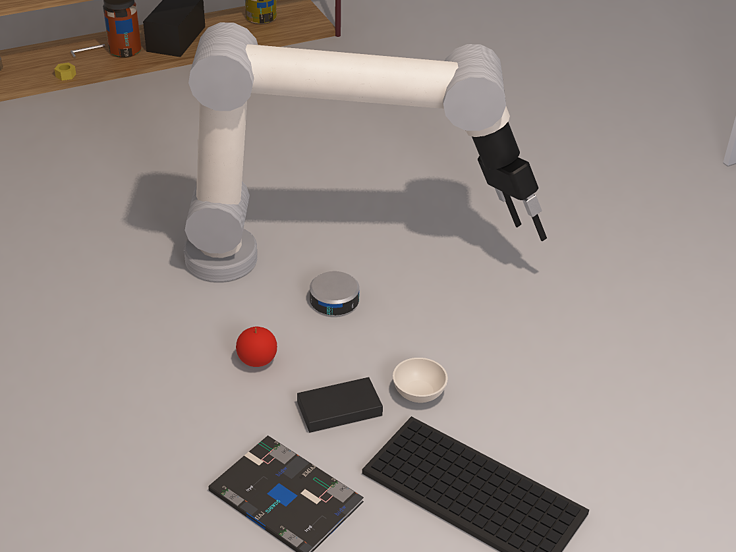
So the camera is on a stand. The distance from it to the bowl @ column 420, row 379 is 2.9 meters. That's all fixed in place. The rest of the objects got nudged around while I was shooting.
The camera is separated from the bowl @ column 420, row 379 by 2.9 meters.
